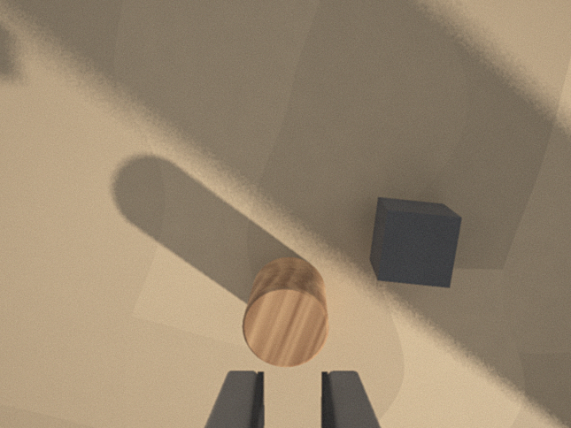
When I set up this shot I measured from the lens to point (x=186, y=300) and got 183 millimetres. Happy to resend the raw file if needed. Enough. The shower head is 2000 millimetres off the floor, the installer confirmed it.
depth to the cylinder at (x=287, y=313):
150 millimetres
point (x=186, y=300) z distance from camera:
183 millimetres
